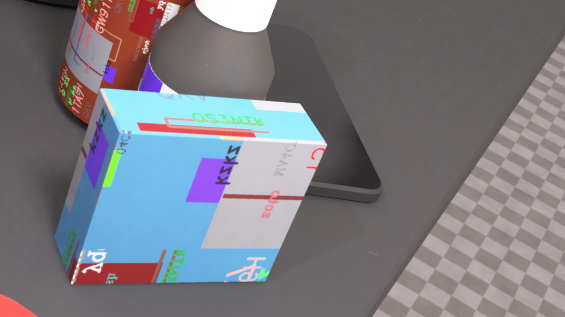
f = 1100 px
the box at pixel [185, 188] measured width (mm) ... 89
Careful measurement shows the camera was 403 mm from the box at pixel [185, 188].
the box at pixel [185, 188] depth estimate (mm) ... 403
